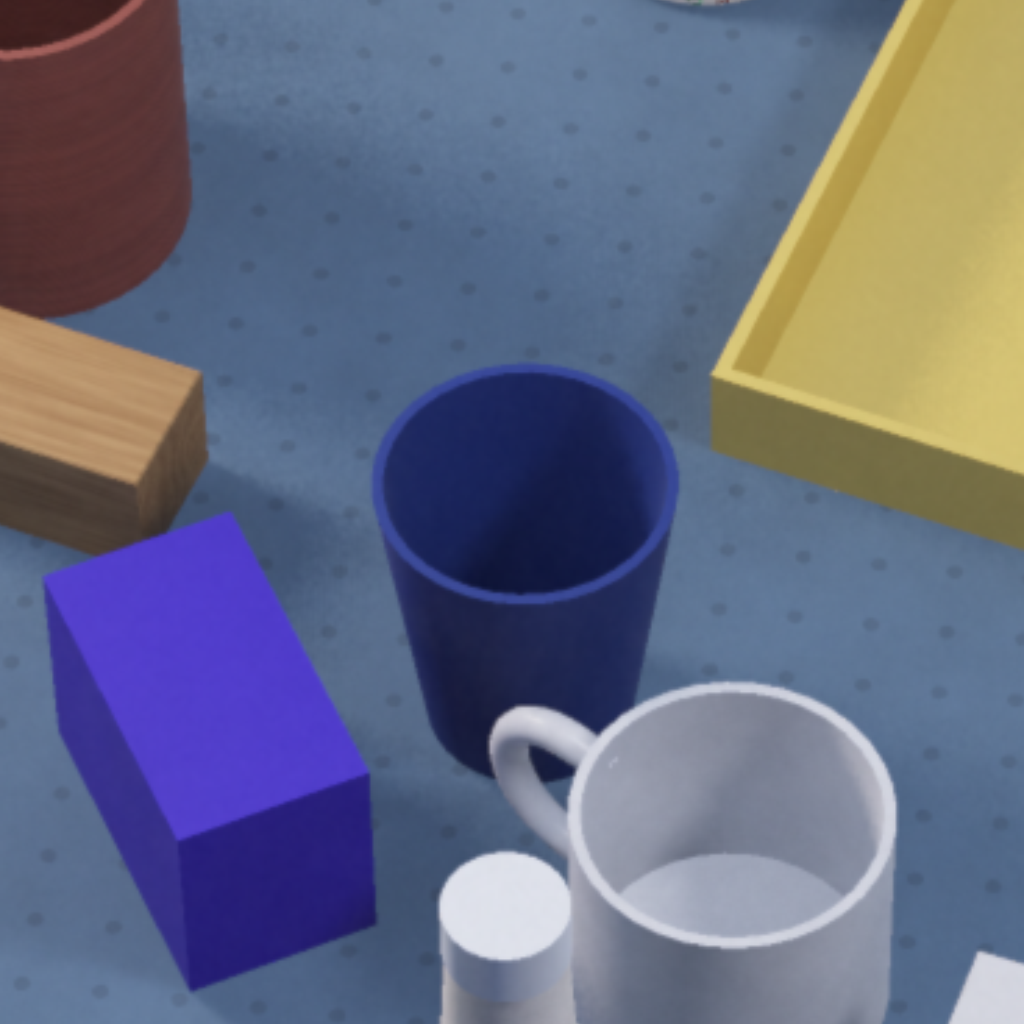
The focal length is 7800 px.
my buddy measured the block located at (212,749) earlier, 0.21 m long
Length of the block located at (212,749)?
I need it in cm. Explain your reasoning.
Actual size: about 21.0 cm, as given
Answer: 21.0 cm
